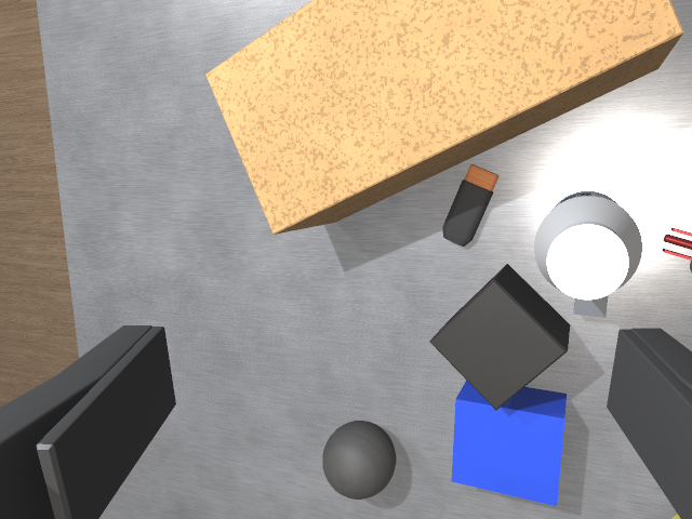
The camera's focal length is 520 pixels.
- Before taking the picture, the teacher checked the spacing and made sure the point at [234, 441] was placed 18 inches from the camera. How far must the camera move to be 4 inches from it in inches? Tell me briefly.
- That would be 14 inches.
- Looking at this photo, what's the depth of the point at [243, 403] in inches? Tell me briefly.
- 17.6 inches.
